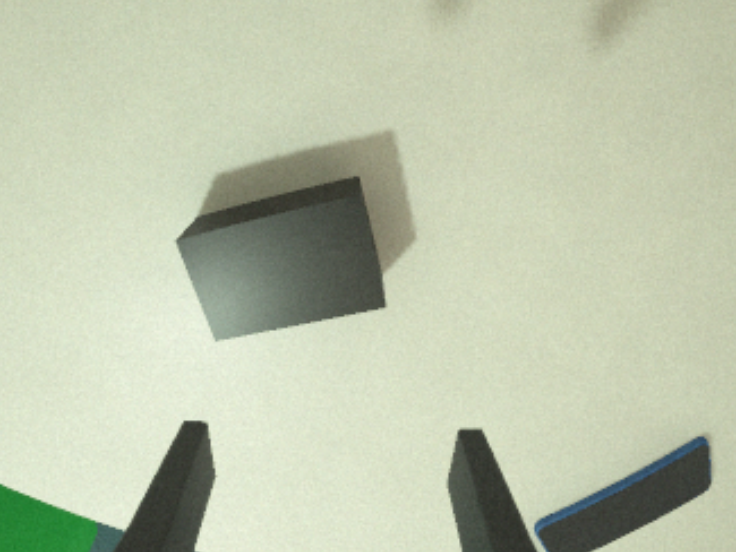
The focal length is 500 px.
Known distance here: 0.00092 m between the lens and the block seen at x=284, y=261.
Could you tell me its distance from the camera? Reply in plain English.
Roughly 0.2 m. The 0.00092 m figure must have the wrong number or unit.
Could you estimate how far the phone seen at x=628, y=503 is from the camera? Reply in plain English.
0.311 m, roughly.
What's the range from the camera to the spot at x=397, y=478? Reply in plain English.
Maybe 0.299 m.
